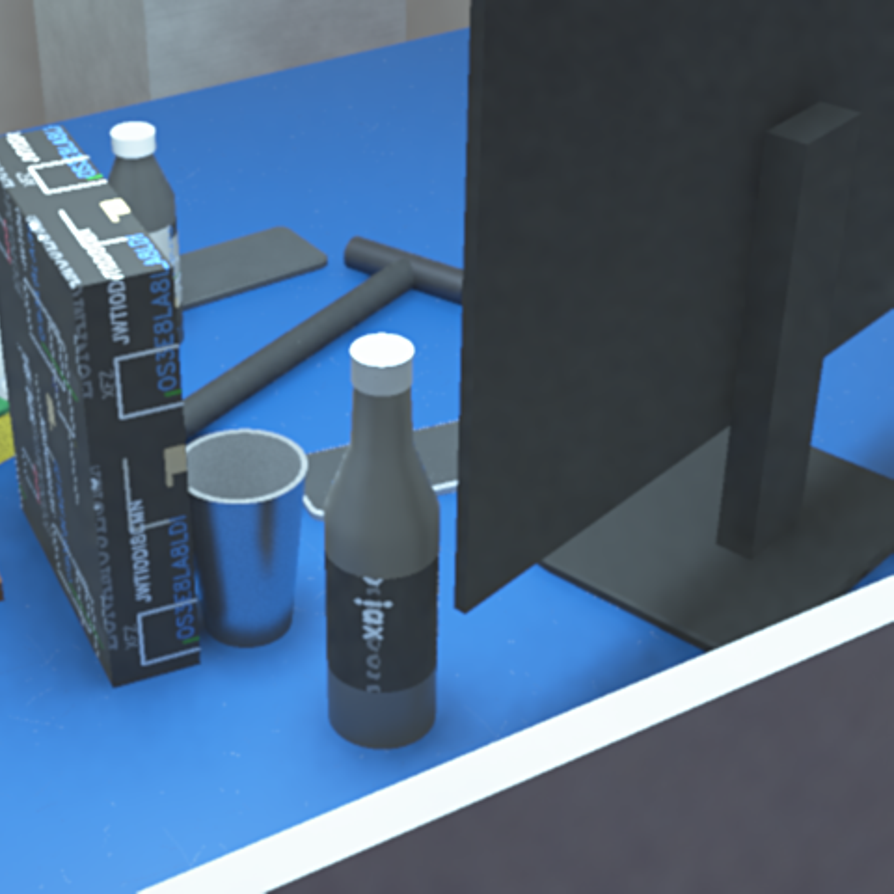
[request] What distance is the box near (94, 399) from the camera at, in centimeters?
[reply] 94cm.
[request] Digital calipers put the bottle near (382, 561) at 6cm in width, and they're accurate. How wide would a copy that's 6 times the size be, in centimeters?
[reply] 36cm.
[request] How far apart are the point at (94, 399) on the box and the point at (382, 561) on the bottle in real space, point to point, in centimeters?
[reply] 18cm.
